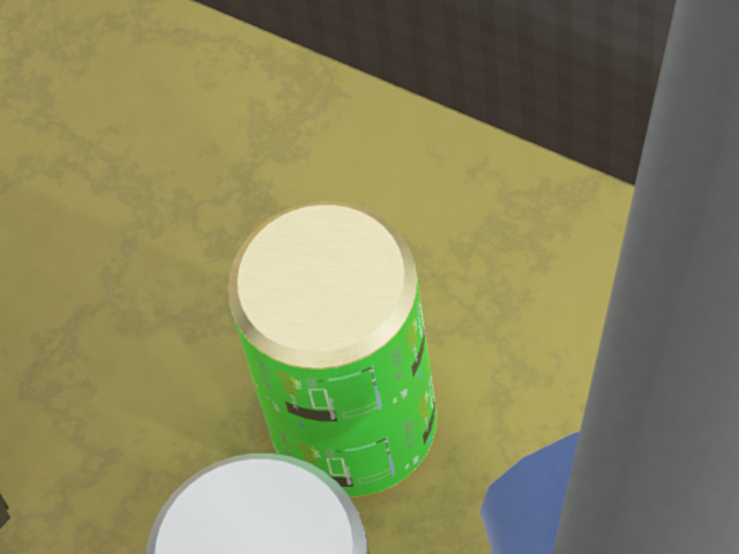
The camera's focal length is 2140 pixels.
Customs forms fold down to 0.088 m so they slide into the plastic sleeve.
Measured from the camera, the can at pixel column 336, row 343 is 0.73 m away.
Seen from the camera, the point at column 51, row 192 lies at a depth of 0.91 m.
